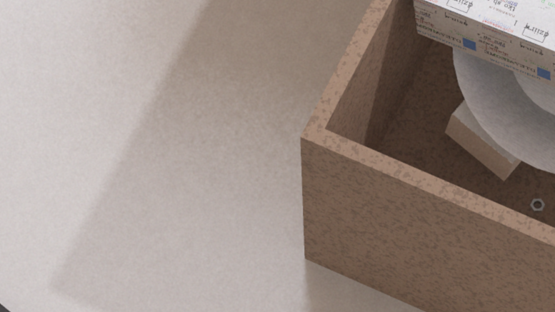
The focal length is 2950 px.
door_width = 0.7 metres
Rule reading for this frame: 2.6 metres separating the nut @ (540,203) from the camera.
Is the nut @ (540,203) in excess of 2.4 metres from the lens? yes
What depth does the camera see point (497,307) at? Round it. That's 2.5 metres.
